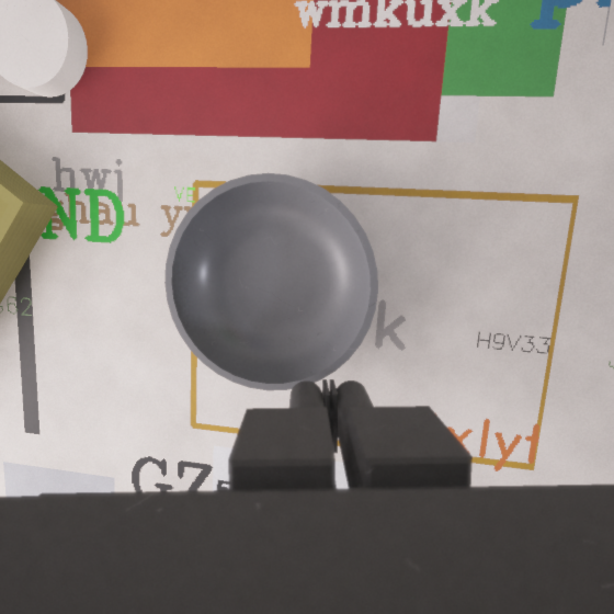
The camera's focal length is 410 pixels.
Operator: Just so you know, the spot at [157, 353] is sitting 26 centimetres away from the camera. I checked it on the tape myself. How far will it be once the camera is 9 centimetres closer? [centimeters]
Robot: 17
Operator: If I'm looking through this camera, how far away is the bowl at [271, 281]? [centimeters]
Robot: 23.6
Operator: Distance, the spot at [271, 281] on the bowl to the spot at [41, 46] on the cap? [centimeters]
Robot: 17.9
